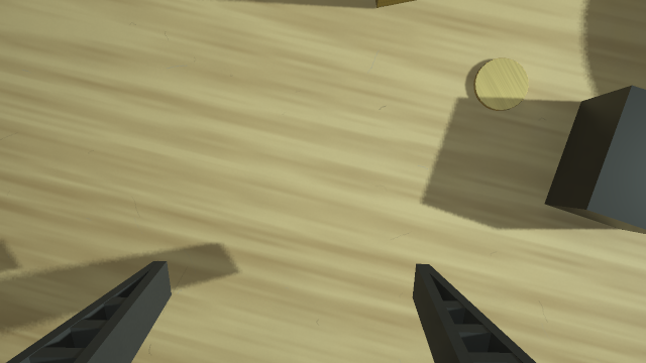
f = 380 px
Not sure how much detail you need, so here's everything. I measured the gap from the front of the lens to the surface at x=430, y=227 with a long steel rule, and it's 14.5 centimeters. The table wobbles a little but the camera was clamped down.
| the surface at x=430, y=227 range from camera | 14.5 centimeters. |
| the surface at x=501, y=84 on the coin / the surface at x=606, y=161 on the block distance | 4.4 centimeters. |
